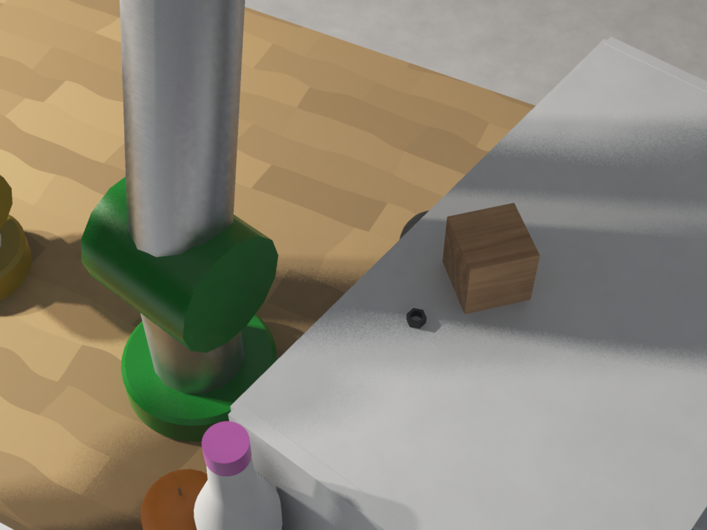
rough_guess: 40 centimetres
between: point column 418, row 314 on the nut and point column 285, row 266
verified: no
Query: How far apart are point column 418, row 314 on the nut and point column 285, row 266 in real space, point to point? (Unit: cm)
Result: 29.4
